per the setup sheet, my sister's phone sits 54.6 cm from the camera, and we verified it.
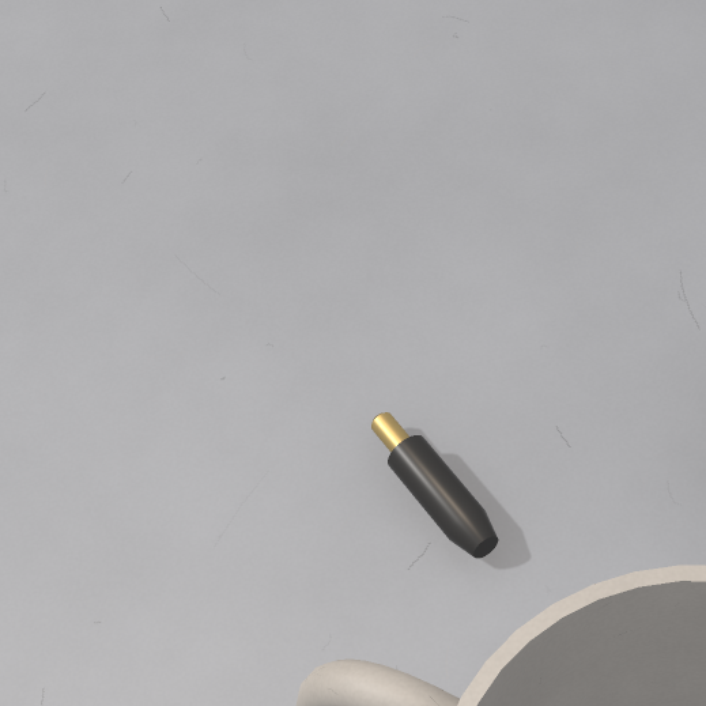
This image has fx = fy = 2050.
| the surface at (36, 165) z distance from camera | 52.4 cm |
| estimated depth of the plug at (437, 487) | 44.2 cm |
